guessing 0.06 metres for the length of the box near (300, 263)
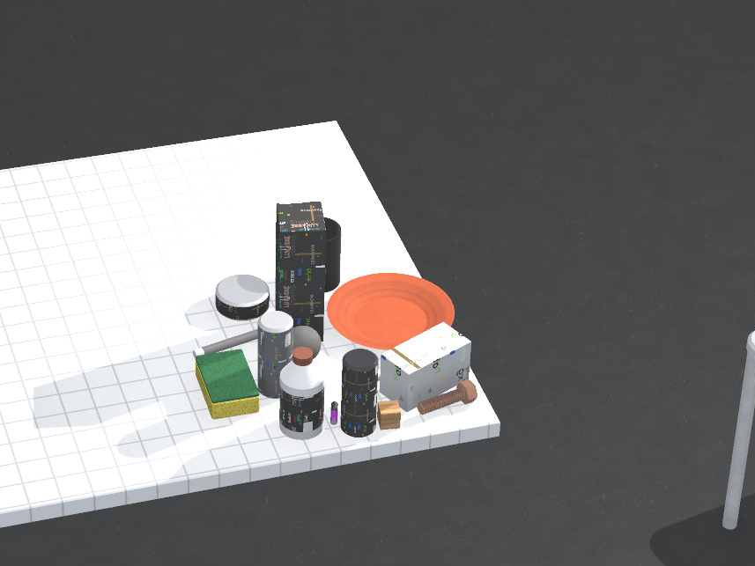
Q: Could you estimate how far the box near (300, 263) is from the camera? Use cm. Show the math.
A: True size ≈ 19.5 cm
Edges: (299, 325), (301, 202)
Apparent size = sqrt((301 - 299)^2 + (325 - 202)^2) = 123 px
Focal length ≈ 2660 px
Depth = focal length * true size / apparent size = 2660 * 19.5 / 123 = 421.7 cm
